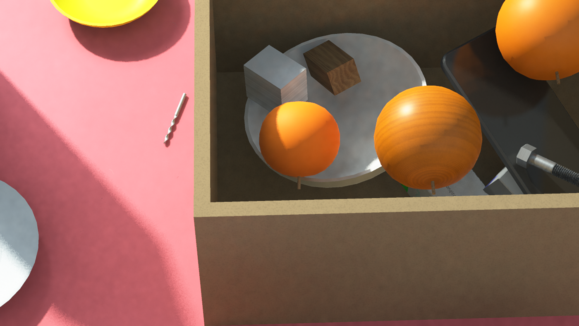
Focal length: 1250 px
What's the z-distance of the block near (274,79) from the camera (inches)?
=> The depth is 39.2 inches.
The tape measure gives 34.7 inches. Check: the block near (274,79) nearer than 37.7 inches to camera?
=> yes
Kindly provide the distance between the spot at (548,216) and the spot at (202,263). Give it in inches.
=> It comes to 8.6 inches.
